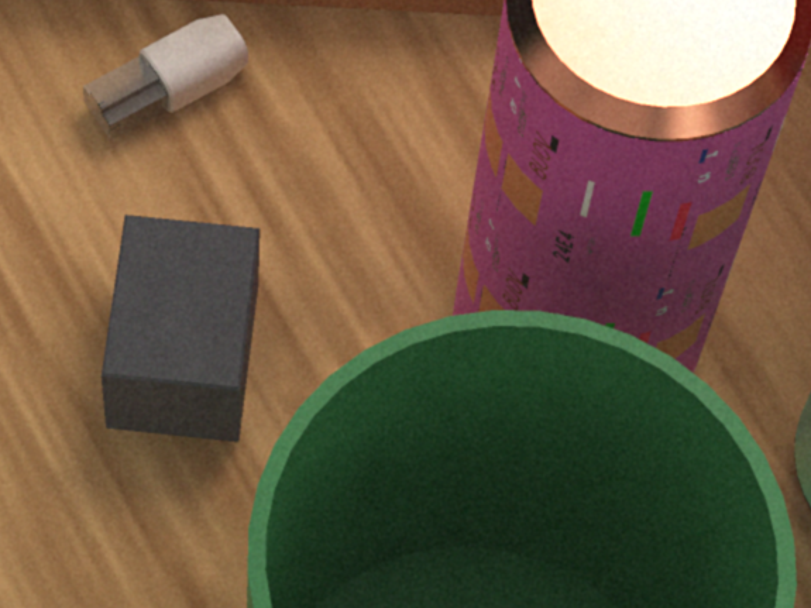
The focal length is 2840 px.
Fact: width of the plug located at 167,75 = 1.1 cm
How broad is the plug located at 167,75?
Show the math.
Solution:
True span ~ 1.1 cm, as given
So the width is 1.1 cm.
